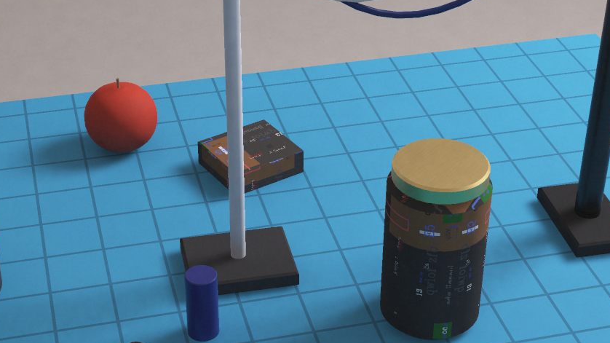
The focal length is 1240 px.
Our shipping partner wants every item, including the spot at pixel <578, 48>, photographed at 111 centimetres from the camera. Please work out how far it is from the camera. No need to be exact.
145 centimetres.

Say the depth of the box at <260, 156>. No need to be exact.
120 centimetres.

